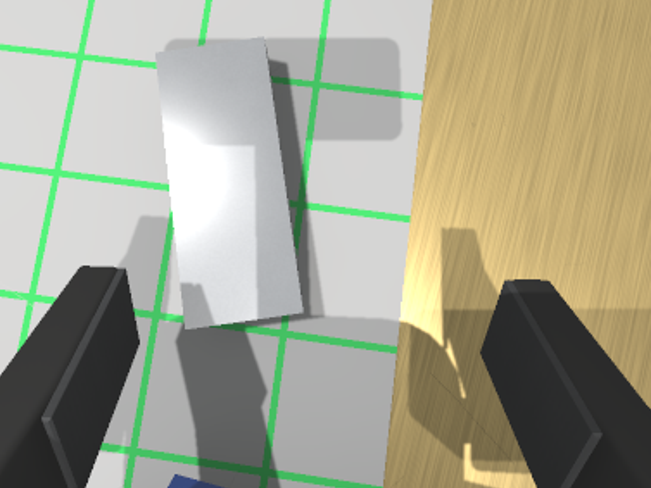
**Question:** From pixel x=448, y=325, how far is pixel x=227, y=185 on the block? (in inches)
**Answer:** 3.1 inches

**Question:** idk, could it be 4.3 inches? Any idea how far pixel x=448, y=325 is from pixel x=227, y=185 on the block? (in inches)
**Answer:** 3.1 inches

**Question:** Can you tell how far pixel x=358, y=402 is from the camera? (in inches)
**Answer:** 5.7 inches

